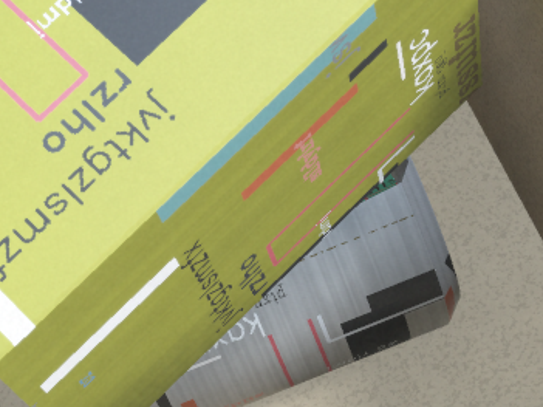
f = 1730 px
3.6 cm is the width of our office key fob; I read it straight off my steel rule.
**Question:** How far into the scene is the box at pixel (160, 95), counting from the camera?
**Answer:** approximately 32.5 cm

